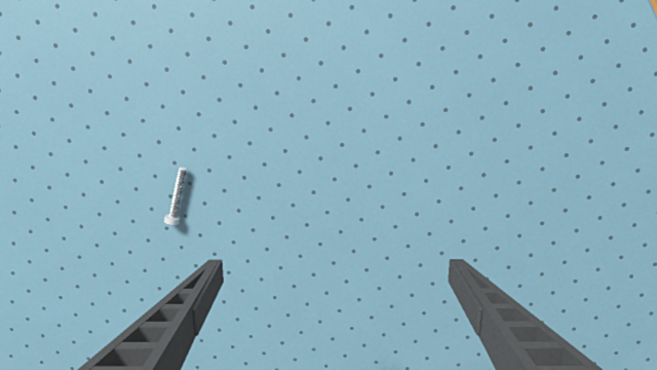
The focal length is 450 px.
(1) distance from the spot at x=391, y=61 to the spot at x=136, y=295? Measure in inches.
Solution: Approximately 7.6 inches.
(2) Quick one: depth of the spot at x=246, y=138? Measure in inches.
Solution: Approximately 9.3 inches.
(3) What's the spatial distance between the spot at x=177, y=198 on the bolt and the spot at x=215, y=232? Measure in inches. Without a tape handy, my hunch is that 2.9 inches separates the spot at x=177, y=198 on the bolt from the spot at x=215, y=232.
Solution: Approximately 1.1 inches.
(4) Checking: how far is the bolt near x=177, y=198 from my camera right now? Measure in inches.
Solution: Approximately 9.4 inches.
